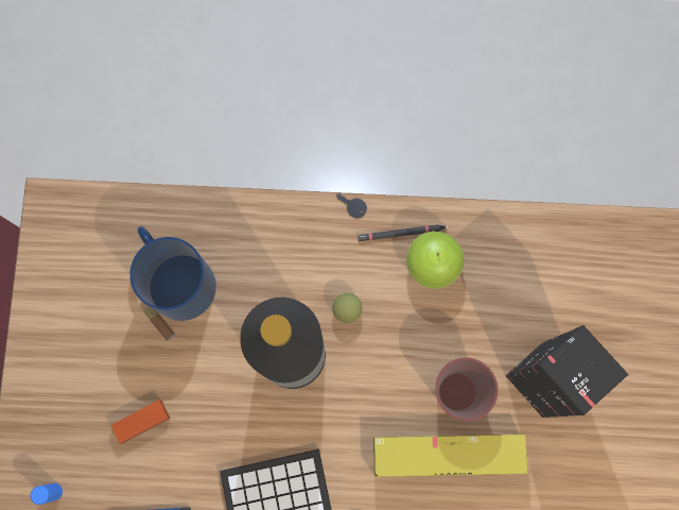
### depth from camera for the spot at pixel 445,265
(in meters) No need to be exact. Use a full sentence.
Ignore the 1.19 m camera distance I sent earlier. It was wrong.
In camera coordinates, the spot at pixel 445,265 has a depth of 1.14 m.

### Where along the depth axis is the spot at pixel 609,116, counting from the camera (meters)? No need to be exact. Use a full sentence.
Seen from the camera, the spot at pixel 609,116 lies at a depth of 2.14 m.

